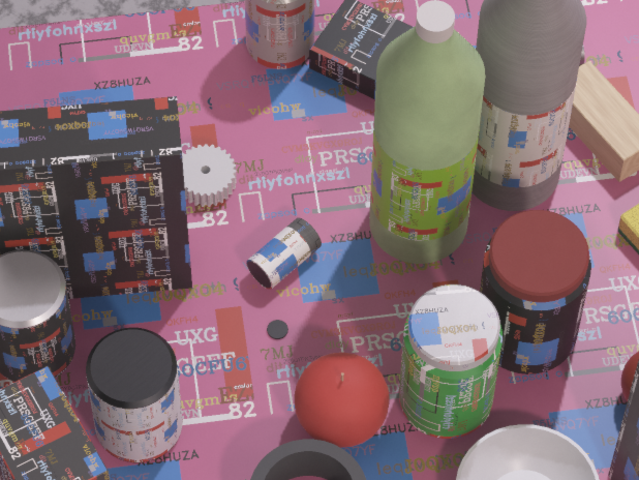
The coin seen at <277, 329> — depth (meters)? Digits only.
2.07
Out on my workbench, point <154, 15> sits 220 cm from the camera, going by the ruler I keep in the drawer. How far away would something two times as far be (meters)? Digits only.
4.4
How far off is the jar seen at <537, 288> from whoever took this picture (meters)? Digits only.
1.9
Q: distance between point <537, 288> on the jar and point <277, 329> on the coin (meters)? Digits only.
0.25
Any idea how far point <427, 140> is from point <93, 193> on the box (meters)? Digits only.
0.27
